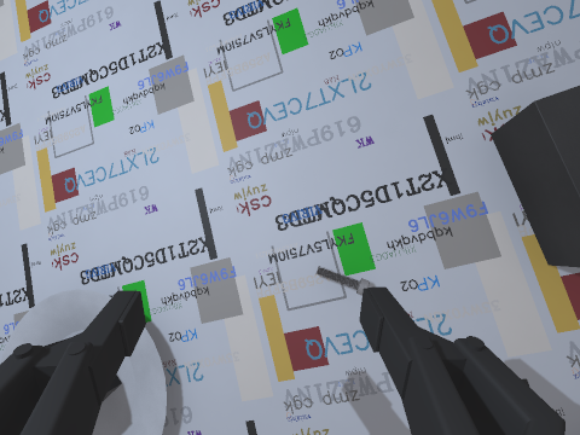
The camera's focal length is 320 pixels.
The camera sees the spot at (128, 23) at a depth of 31.6cm.
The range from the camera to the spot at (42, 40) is 33.1cm.
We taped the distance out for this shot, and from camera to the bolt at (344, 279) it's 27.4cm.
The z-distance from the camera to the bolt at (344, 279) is 27.4cm.
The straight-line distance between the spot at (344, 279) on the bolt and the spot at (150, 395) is 20.7cm.
